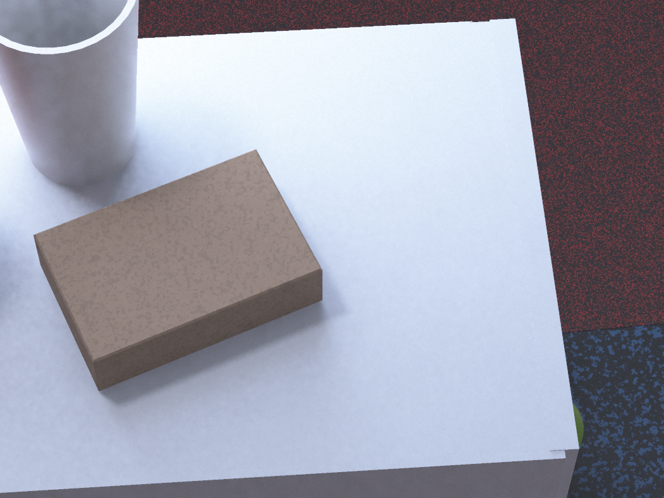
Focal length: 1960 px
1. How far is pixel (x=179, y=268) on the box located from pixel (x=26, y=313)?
7 cm
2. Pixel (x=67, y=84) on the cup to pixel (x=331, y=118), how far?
14.1 cm
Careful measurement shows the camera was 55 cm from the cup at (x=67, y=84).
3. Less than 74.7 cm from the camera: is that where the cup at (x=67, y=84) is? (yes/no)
yes
